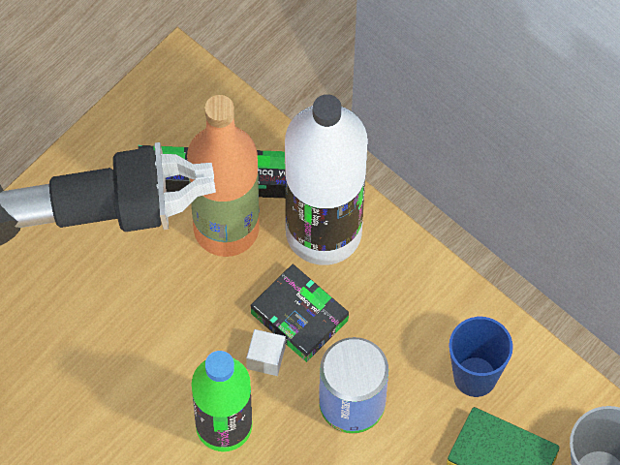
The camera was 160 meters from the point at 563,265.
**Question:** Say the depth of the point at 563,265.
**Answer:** Roughly 3.68 meters. The 160 meters figure must have the wrong number or unit.

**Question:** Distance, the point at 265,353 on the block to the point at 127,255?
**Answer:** About 0.21 meters

